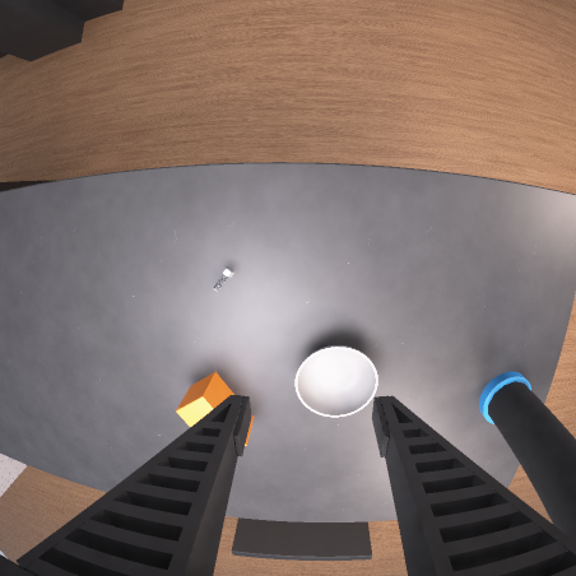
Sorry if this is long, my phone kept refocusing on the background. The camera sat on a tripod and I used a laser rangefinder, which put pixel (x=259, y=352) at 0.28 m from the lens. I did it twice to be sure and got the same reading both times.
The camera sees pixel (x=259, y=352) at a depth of 0.28 m.
